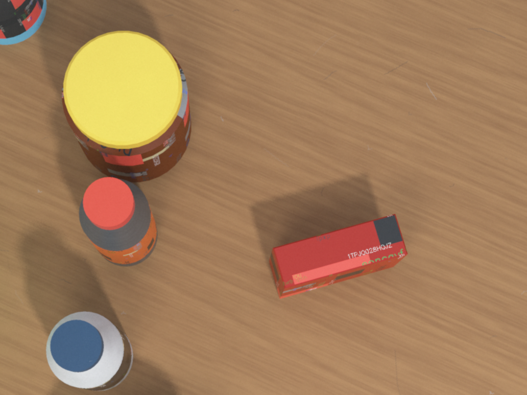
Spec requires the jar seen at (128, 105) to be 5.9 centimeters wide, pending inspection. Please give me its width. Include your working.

Distance ≈ 78.9 cm
Endpoints: (74, 134), (184, 76)
Span in pixels = √((184 − 74)² + (134 − 76)²) = 124 px
Focal length ≈ 1240 px
True span = distance × span in pixels / focal length = 78.9 × 124 / 1240 = 7.9 cm
